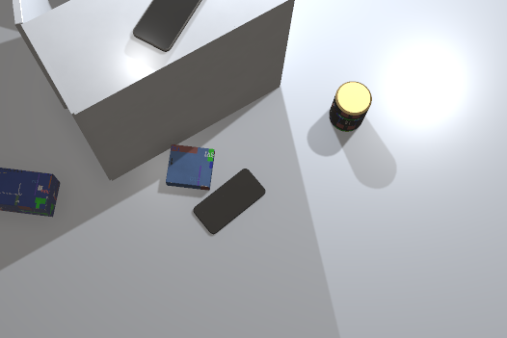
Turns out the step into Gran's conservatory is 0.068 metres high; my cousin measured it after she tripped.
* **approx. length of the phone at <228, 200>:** 0.14 metres
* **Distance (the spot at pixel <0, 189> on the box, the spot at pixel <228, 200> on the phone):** 0.45 metres
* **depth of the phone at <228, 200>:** 1.52 metres
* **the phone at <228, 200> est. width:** 0.07 metres
